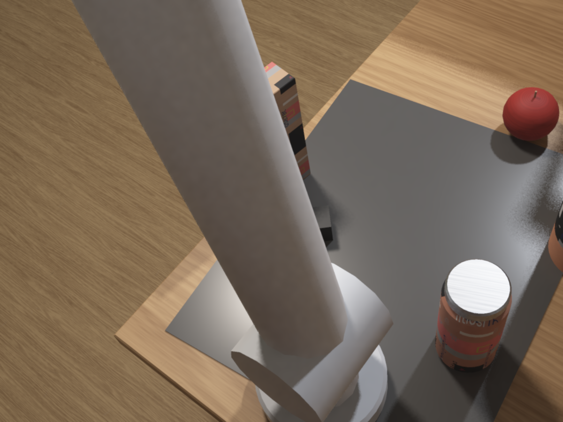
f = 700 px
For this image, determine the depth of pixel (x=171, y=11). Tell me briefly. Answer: 33.6 centimeters or so.
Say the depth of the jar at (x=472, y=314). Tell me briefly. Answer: Roughly 63.5 centimeters from the viewpoint.
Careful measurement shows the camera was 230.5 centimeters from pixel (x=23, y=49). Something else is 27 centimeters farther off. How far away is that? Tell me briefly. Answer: That would be 257.5 centimeters.
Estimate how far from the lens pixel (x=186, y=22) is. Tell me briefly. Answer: Depth: 34.3 centimeters.
